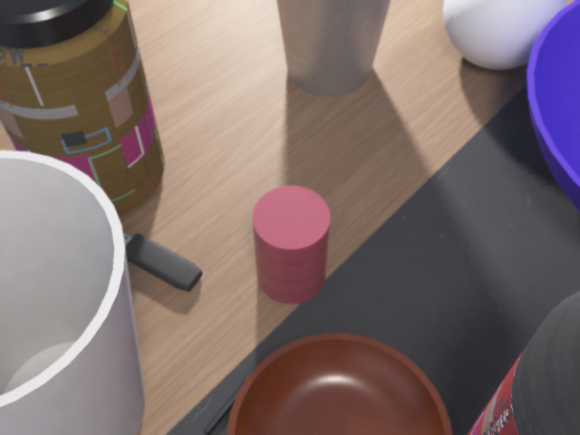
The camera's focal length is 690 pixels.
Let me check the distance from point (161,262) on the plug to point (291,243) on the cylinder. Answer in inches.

3 in

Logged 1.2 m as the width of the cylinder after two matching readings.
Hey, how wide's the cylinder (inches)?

About 1.2 in, going by the photo. Is 1.2 m a typo?

